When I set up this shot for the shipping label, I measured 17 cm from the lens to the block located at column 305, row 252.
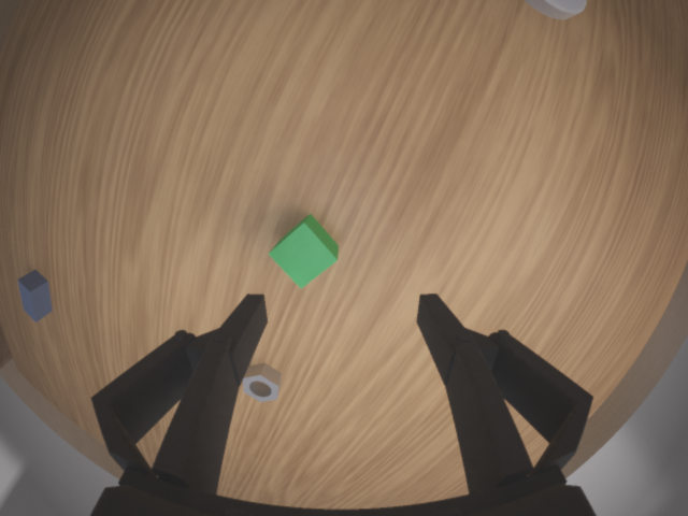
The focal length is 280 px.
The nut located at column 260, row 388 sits 24.1 cm from the camera.
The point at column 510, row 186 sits 18.4 cm from the camera.
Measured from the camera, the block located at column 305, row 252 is 17 cm away.
